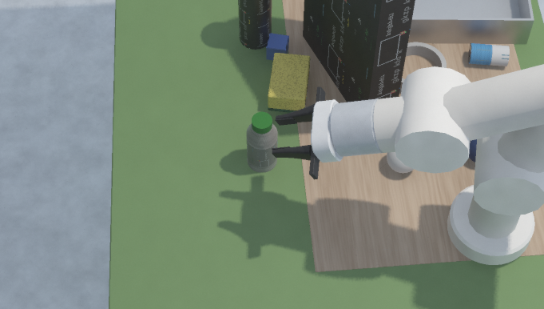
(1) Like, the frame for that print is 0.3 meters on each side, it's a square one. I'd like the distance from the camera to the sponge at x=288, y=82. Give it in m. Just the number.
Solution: 1.65
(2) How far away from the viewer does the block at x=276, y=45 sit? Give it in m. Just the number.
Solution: 1.7
